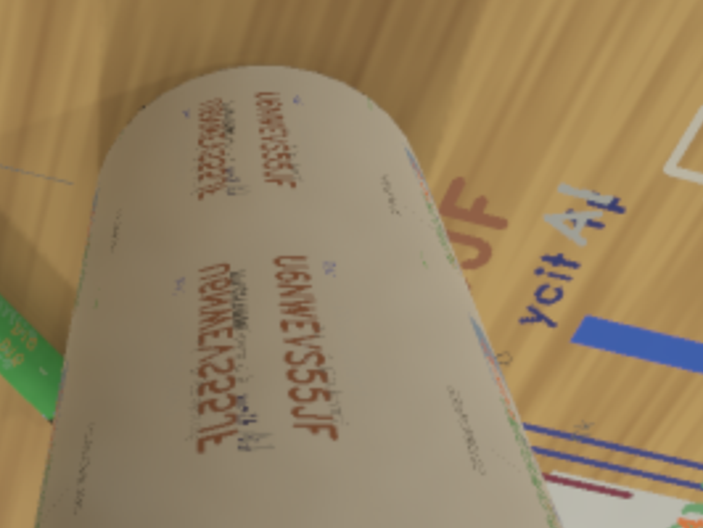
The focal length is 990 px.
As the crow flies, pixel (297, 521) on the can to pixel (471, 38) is 119 millimetres.
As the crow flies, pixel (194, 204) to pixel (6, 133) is 65 millimetres.
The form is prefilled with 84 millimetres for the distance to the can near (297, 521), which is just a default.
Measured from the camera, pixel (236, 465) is 98 millimetres away.
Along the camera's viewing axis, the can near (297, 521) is 92 millimetres out.
